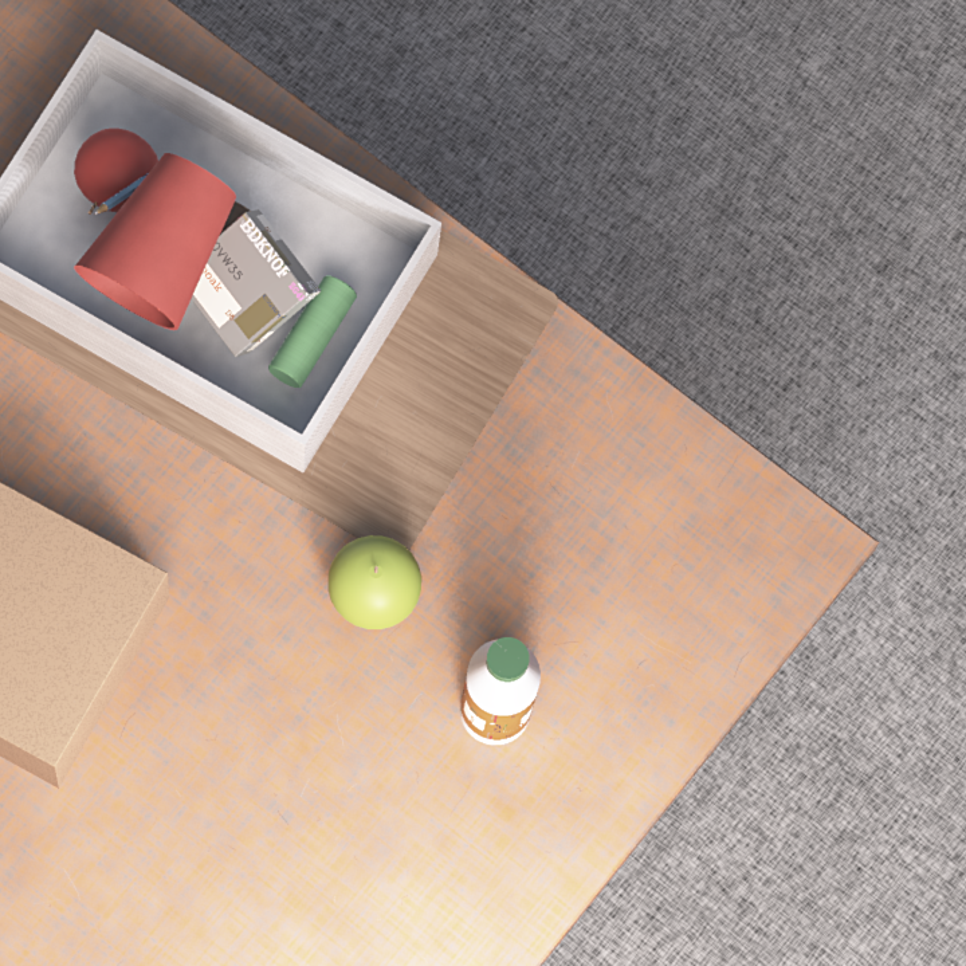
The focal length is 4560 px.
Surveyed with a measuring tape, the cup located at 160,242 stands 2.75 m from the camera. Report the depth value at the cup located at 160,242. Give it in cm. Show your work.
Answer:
Distance = 275.0 cm, as given
There's nothing to calculate: the depth is 275.0 cm.
